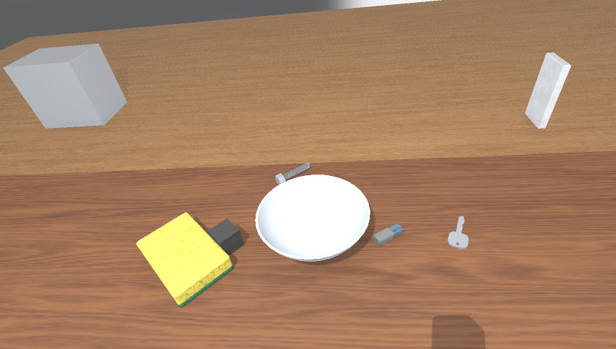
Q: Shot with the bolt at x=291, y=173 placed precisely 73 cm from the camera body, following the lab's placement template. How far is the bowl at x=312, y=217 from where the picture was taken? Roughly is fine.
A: around 64 cm
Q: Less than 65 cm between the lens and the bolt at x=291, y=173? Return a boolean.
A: false
